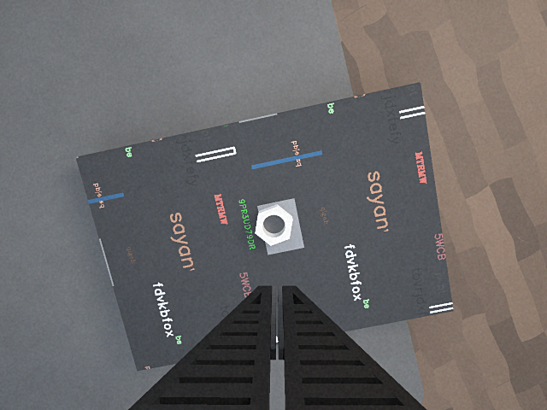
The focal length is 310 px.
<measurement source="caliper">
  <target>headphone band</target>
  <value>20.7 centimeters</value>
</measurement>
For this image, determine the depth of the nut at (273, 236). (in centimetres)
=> 17.7
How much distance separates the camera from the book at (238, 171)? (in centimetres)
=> 17.9
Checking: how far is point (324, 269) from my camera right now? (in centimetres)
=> 18.6
